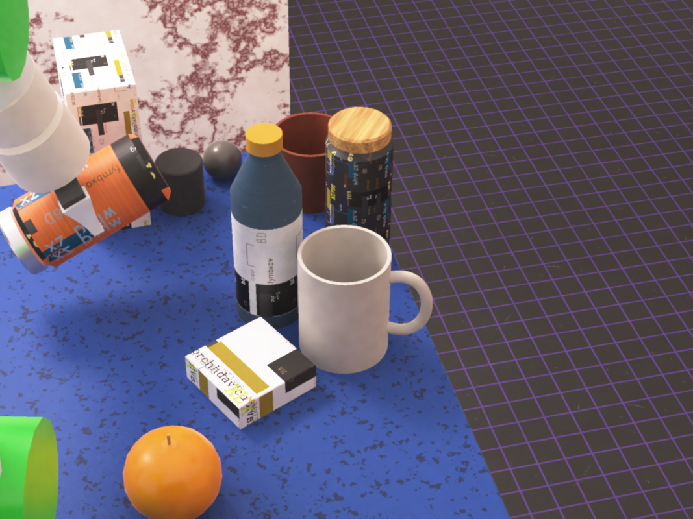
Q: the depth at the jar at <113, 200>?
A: 110.7 cm
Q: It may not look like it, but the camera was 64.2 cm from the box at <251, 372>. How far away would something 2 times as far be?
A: 128.4 cm
